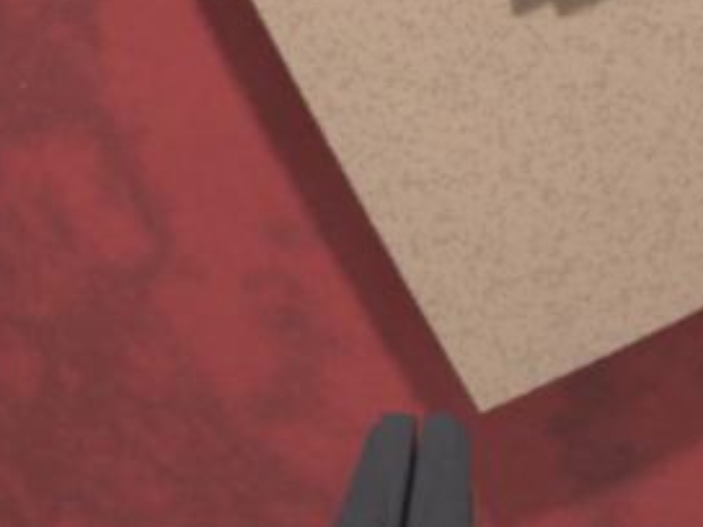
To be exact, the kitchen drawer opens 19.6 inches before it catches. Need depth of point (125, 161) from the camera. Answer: 10.2 inches
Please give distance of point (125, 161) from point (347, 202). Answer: 2.9 inches
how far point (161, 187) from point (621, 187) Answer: 5.7 inches
